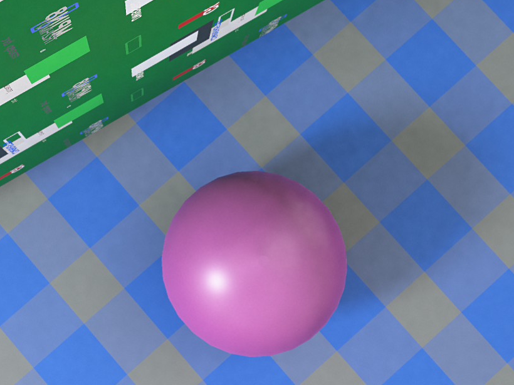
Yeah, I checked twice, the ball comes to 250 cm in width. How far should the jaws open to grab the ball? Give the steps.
250 cm can't be right, so I'll go by the picture.
Depth ≈ 30.2 cm
Edges: (186, 325), (322, 202)
Size in pixels = √((322 - 186)² + (325 - 202)²) = 183 px
Focal length ≈ 1020 px
Physical size = depth × size in pixels / focal length = 30.2 × 183 / 1020 = 5.4 cm
